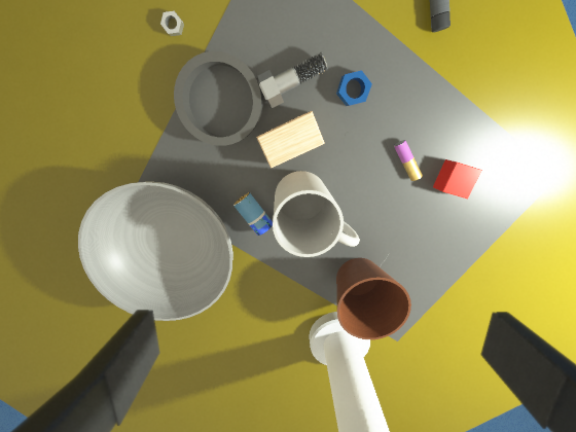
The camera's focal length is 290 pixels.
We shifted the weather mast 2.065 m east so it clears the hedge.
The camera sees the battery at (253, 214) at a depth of 0.361 m.
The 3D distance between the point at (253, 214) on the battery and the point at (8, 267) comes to 0.358 m.
